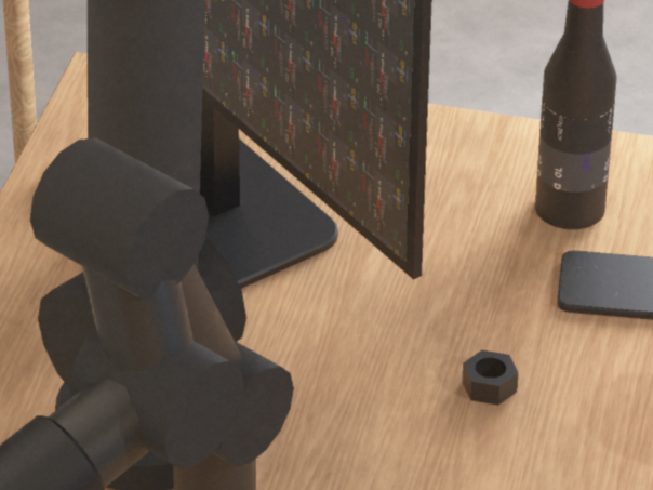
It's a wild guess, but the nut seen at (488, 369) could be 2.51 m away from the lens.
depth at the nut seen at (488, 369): 2.24 m
